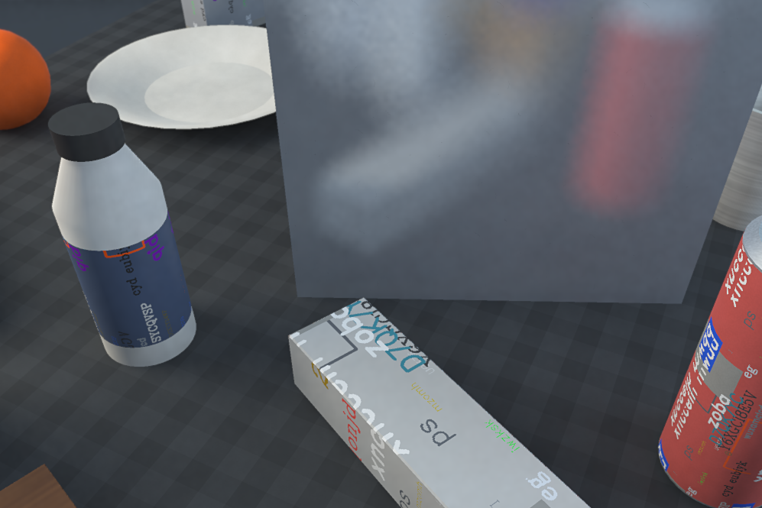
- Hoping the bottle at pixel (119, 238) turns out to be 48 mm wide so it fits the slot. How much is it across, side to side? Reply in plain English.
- The bottle at pixel (119, 238) has a width of 49 mm.
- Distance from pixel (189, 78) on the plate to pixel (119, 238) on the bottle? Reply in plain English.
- The straight-line distance between pixel (119, 238) on the bottle and pixel (189, 78) on the plate is 350 mm.
